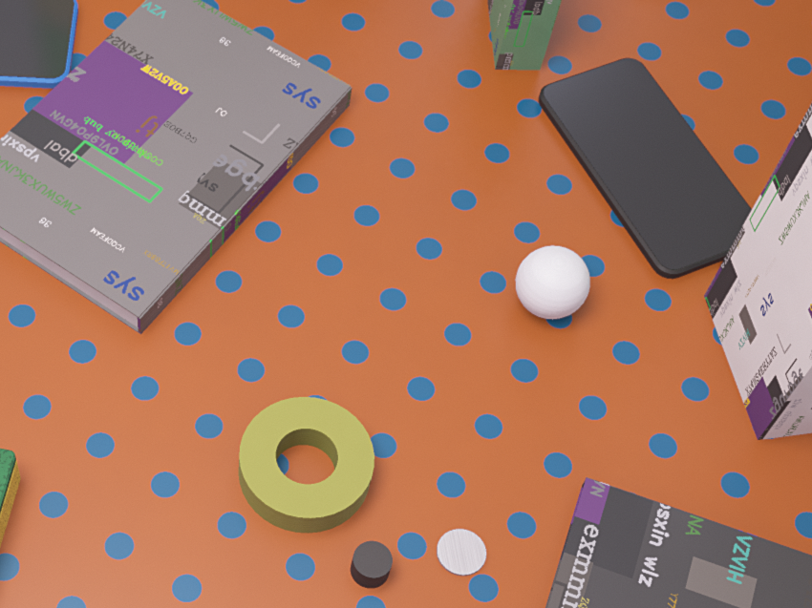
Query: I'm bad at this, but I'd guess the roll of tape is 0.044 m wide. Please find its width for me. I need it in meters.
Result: Roughly 0.068 m.
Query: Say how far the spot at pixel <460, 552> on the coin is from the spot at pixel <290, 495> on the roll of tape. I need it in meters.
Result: Roughly 0.091 m.
